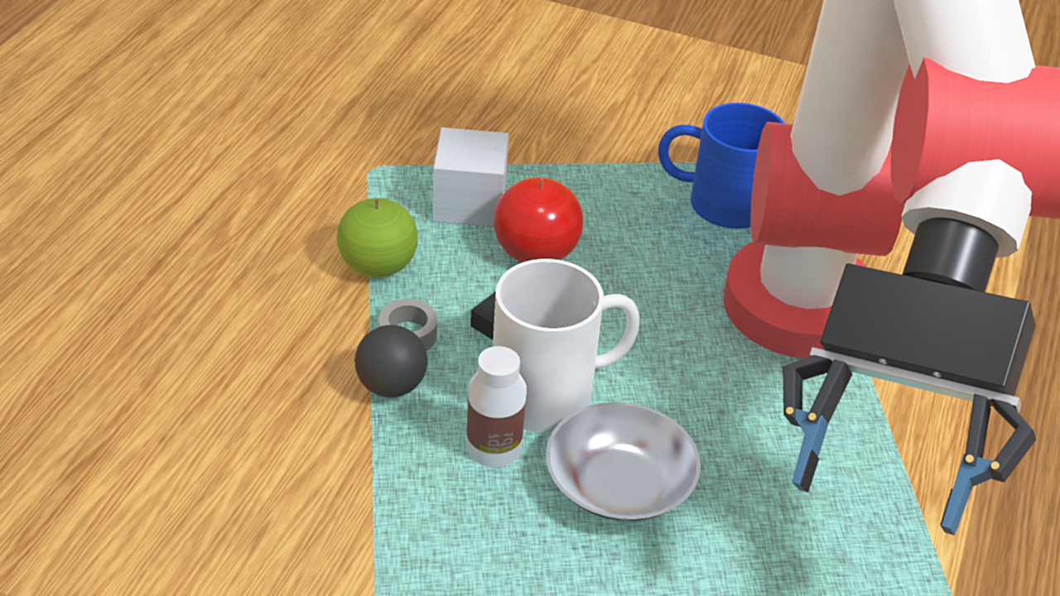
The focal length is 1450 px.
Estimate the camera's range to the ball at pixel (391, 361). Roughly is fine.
Close to 110 centimeters.
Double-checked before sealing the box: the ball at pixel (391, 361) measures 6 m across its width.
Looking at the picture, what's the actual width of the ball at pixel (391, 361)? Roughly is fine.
I think there's been a mix-up: it looks like 6 centimeters, not 6 m.
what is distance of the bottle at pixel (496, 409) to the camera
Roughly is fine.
Its depth is about 105 centimeters.
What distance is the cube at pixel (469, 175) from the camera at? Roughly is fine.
Maybe 126 centimeters.
